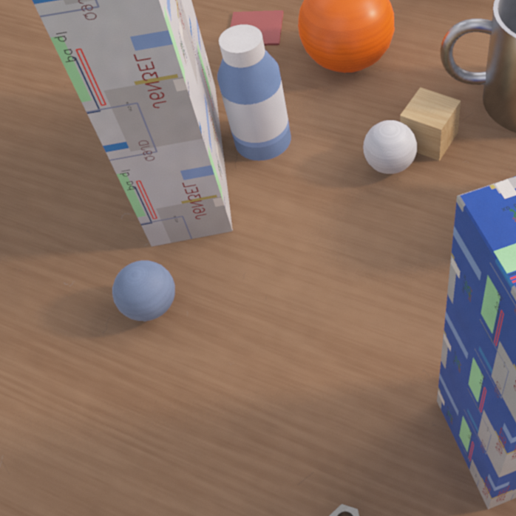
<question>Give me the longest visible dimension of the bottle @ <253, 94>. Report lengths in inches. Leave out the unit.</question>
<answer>4.1</answer>
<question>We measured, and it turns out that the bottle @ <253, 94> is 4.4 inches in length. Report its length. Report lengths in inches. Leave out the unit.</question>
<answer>4.4</answer>
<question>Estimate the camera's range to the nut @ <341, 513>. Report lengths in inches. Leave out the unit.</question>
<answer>16.6</answer>
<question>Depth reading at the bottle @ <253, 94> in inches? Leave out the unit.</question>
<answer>21.3</answer>
